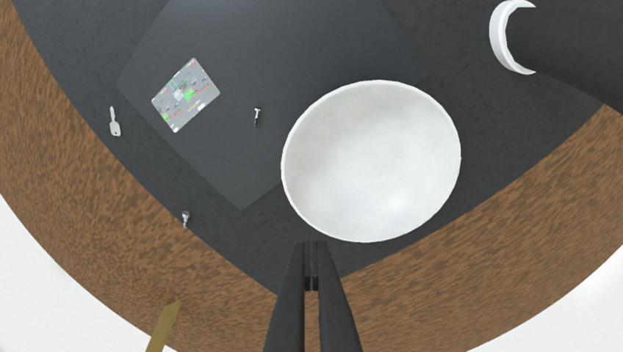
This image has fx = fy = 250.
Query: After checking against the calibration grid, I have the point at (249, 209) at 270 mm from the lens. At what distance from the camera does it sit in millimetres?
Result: 270 mm
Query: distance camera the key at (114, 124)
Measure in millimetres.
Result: 220 mm
